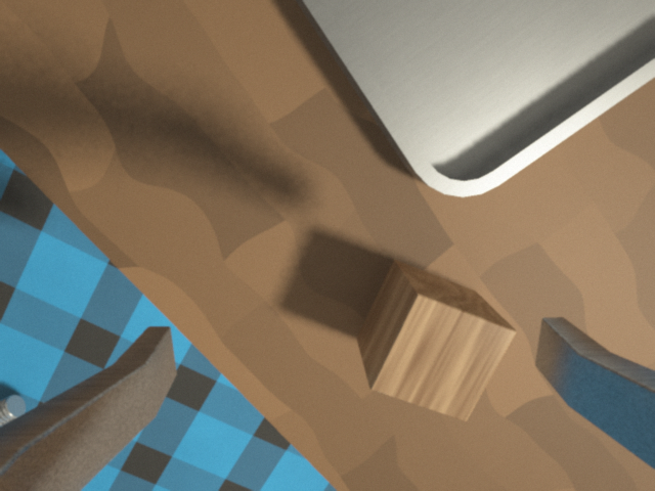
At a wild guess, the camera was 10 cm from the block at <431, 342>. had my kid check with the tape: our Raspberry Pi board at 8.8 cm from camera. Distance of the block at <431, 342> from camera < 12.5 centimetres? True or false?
false

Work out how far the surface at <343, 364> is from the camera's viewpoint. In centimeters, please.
19.8 centimetres or so.

